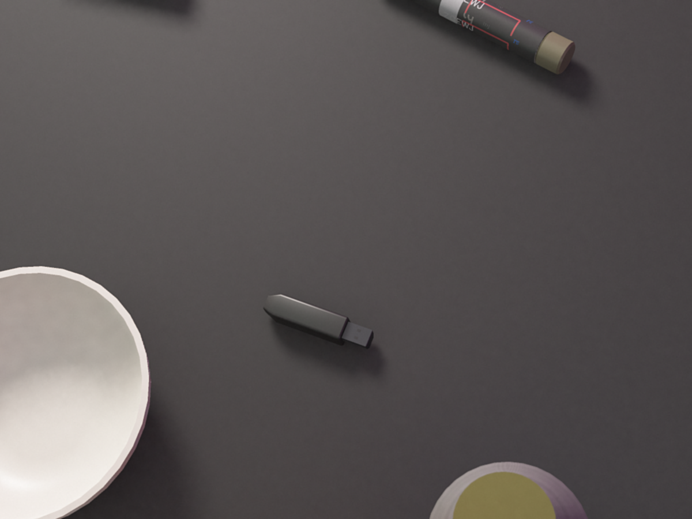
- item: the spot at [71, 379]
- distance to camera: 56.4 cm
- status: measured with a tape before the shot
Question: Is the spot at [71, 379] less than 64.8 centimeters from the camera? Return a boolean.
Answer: true

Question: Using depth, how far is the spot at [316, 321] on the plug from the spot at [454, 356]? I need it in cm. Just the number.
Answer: 6.3

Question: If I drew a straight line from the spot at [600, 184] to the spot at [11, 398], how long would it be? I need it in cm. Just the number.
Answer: 28.7

